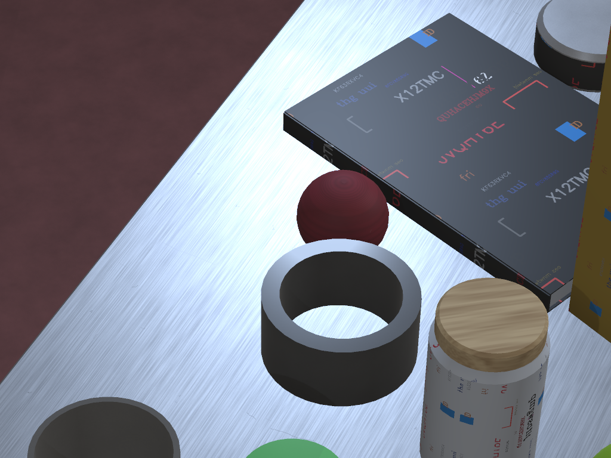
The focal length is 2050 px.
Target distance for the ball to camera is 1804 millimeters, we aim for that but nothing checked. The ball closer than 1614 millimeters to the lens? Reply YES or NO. YES
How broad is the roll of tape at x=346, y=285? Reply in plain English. The roll of tape at x=346, y=285 has a width of 96 millimeters.
